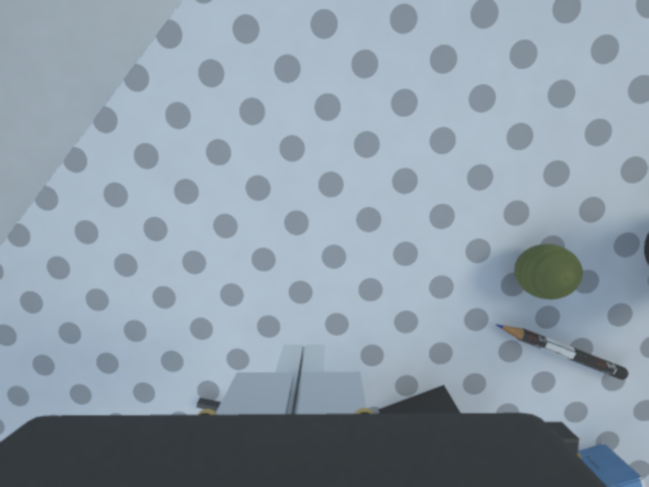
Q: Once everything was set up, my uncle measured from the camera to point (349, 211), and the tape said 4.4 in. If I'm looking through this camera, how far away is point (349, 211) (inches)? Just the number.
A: 4.4
